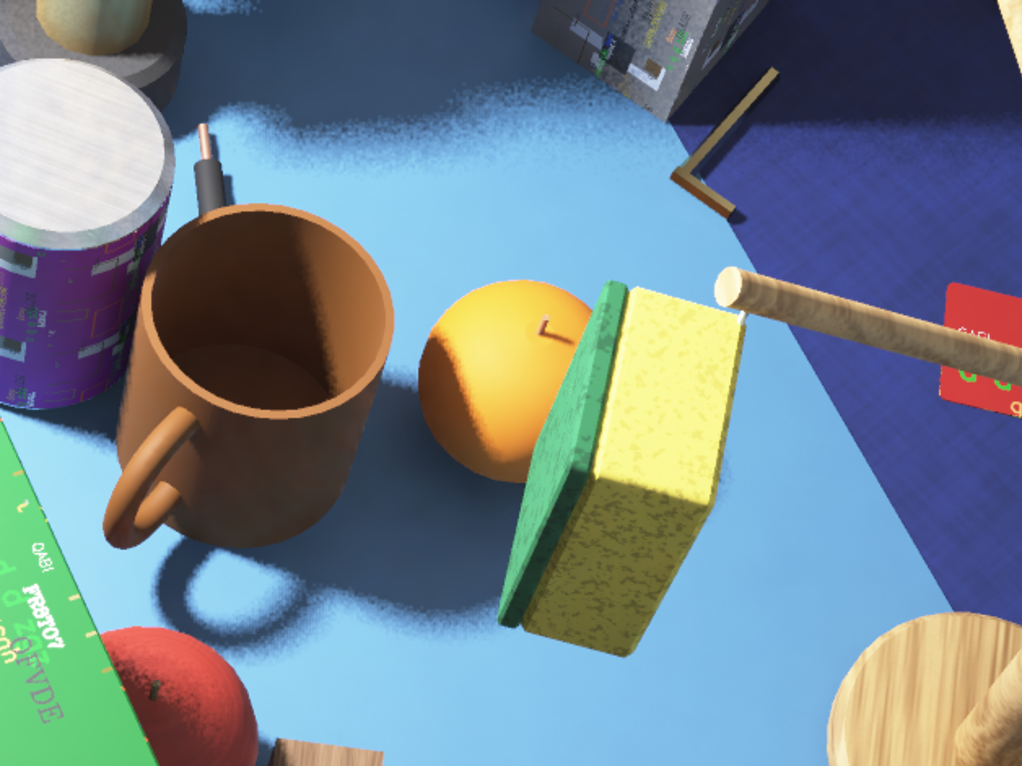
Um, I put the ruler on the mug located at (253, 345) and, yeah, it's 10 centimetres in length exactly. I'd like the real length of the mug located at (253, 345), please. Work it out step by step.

Physical size ≈ 10.0 cm (from the question)
So the length is 10.0 cm.
